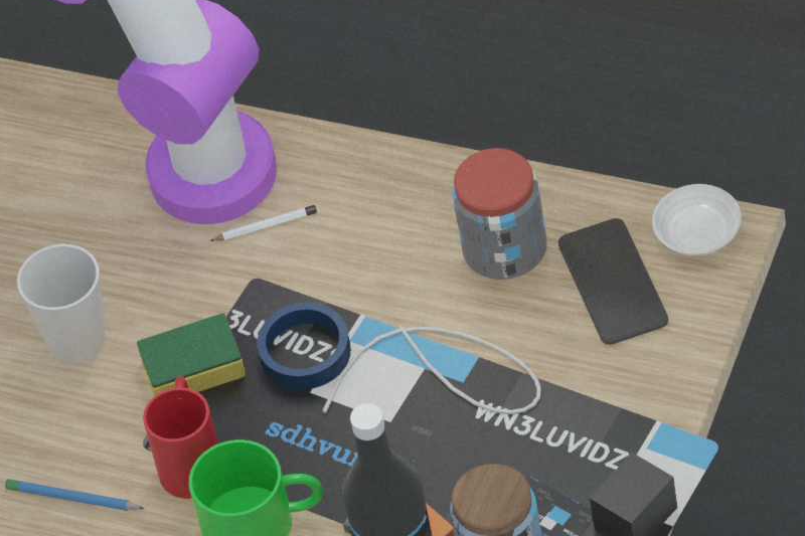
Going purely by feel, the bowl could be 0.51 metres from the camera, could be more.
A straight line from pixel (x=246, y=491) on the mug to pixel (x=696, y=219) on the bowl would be 0.55 metres long.
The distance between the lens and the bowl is 4.85 metres.
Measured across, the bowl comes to 0.09 metres.
